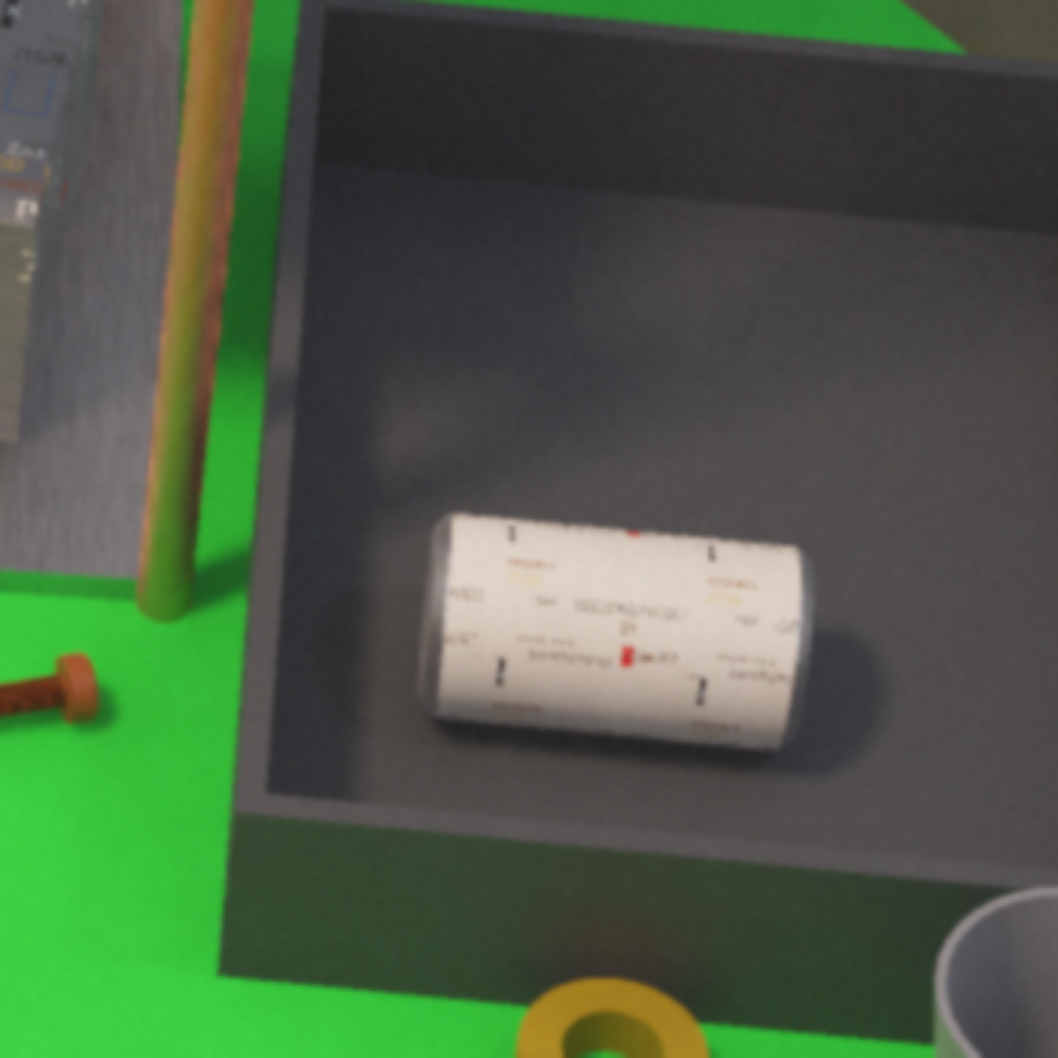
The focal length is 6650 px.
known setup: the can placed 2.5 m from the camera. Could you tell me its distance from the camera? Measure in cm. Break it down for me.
Depth = 250.0 cm, as given
No estimate is needed, so the answer is 250.0 cm.
